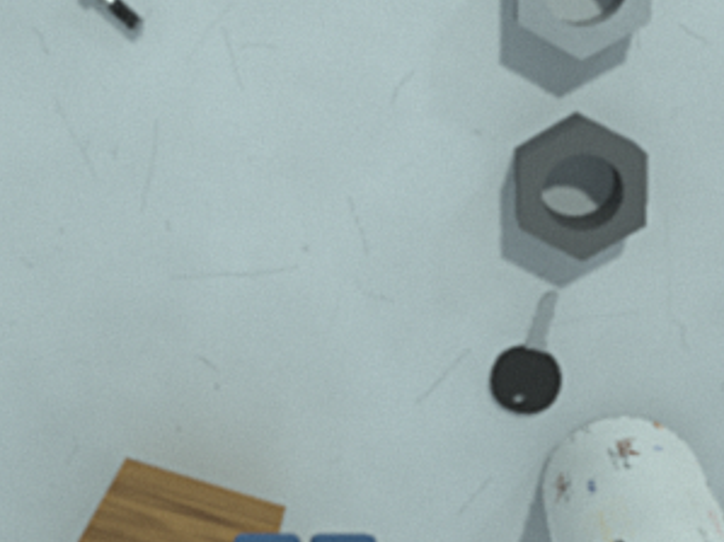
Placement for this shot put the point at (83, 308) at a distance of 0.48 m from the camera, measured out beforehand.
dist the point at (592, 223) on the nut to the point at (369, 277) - 0.09 m
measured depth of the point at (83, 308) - 0.48 m
